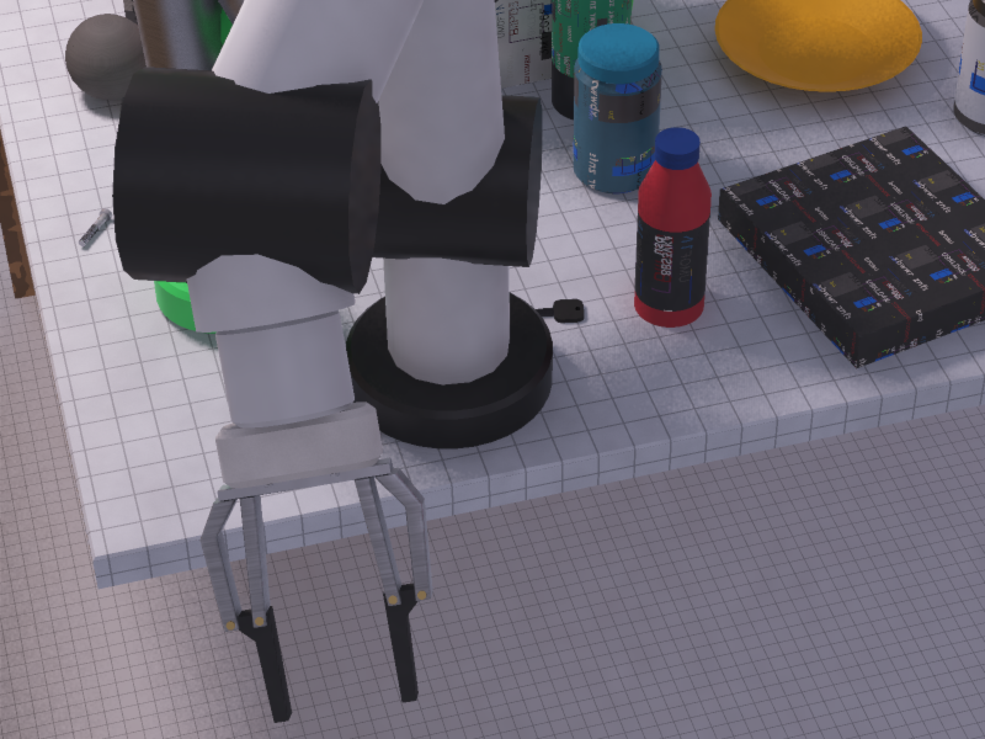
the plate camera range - 1.92 meters
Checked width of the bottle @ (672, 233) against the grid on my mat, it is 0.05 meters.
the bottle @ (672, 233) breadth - 0.05 meters
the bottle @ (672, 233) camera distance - 1.67 meters
